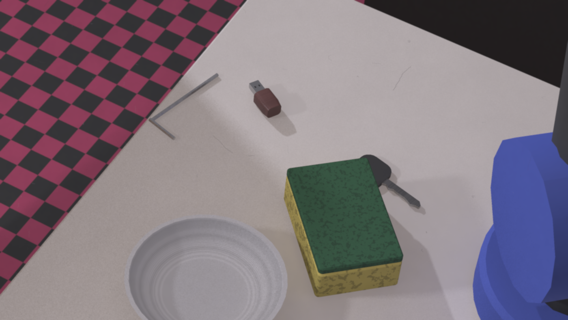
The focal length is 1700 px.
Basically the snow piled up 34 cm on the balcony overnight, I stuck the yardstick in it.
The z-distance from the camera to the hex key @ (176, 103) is 129 cm.
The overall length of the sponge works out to 10 cm.
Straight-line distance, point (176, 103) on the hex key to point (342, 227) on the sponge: 18 cm.
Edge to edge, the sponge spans 7 cm.
